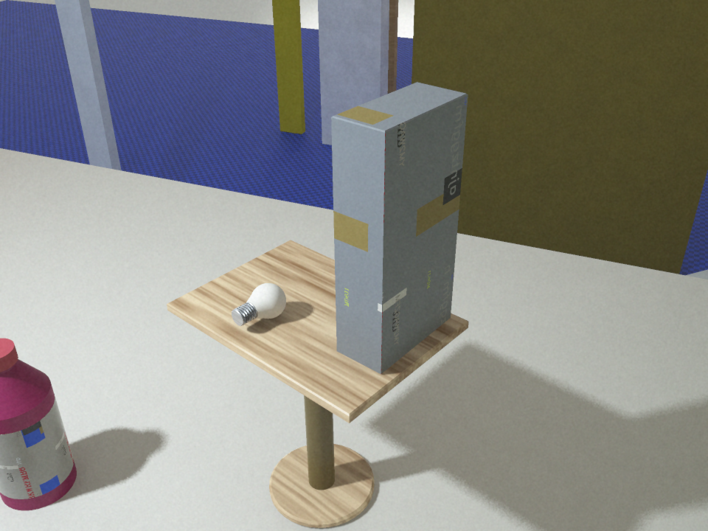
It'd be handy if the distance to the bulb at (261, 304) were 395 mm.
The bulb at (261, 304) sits 529 mm from the camera.
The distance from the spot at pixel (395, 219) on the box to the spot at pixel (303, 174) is 2547 mm.
